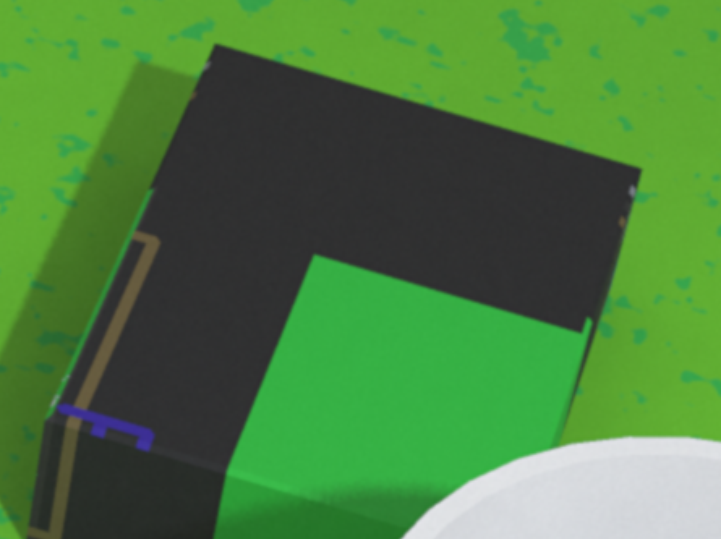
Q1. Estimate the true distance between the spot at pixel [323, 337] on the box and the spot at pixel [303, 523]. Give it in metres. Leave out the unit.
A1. 0.033

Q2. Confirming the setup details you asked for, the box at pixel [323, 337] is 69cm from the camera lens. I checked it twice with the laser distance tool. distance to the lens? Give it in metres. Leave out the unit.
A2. 0.69

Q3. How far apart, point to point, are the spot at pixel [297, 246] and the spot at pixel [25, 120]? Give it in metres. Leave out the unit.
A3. 0.072

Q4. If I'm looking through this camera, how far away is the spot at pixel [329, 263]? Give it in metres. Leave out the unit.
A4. 0.702

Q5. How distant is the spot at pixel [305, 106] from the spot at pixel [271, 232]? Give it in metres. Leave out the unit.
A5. 0.03

